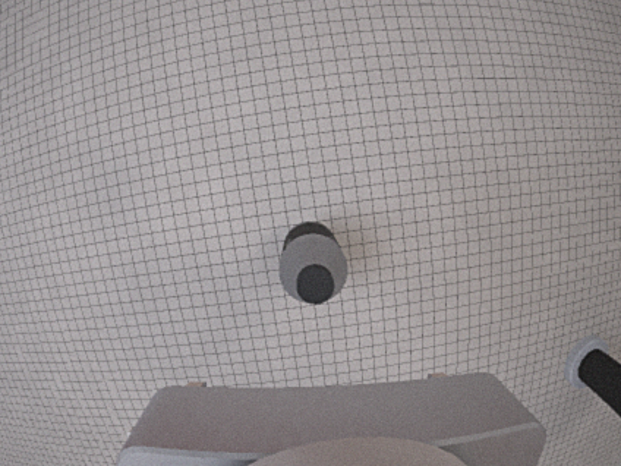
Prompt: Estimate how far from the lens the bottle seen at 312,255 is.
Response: 31.9 centimetres

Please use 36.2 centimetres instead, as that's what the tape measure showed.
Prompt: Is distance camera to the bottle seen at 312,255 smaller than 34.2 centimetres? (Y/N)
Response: N

